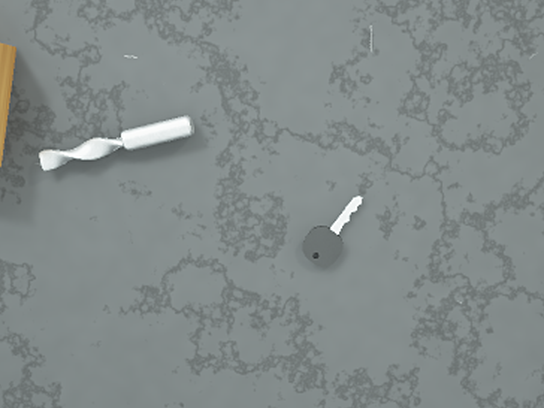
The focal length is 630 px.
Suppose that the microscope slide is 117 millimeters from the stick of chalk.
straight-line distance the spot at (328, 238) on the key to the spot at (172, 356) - 129 millimeters
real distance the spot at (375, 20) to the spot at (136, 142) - 163 millimeters
